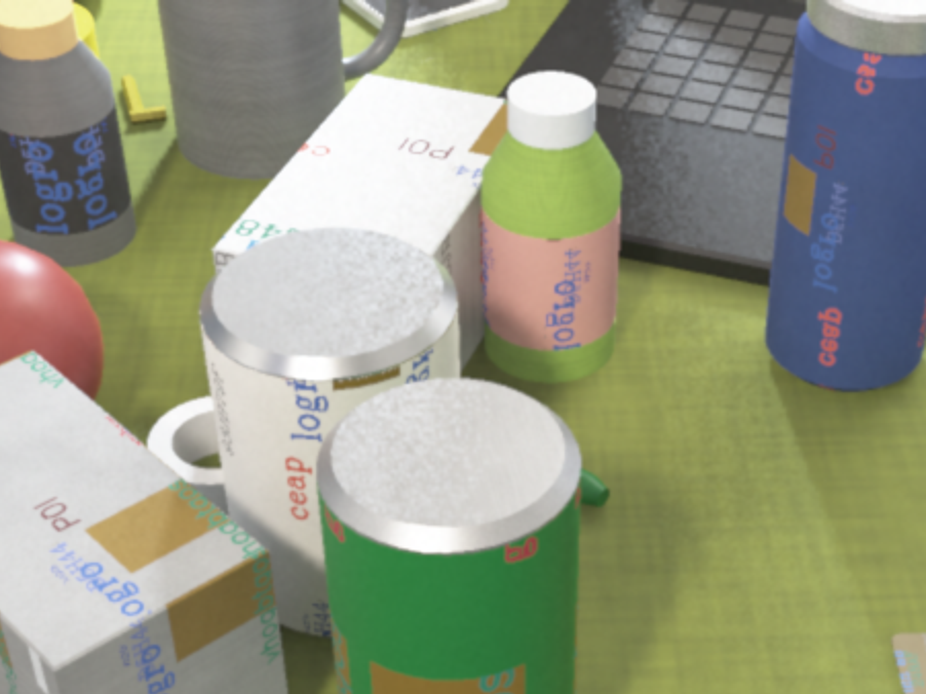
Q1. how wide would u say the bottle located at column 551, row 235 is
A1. 4.8 centimetres

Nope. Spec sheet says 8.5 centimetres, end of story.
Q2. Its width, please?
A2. 8.5 centimetres

